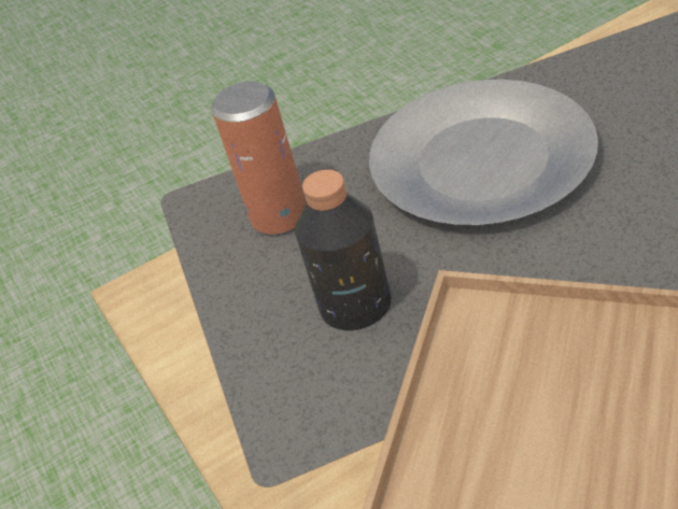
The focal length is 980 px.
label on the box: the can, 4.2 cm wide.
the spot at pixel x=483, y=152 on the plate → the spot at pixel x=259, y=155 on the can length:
17.9 cm
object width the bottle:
4.7 cm
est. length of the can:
11.3 cm
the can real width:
4.2 cm
